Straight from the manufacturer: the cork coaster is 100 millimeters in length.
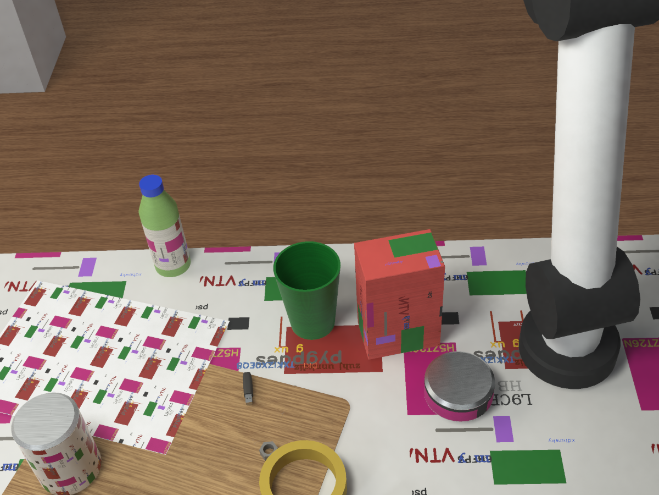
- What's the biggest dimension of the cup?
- 127 millimeters.
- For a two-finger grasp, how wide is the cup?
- 76 millimeters.
